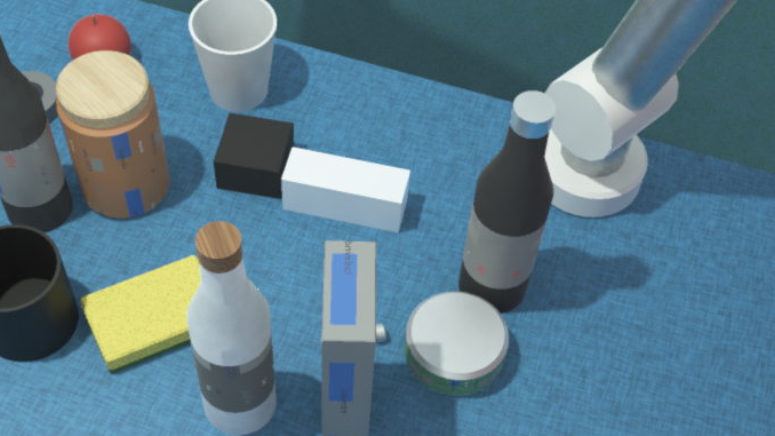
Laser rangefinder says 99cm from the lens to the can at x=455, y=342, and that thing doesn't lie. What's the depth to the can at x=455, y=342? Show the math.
Depth ≈ 99.0 cm (from the question)
Answer: 99.0 cm
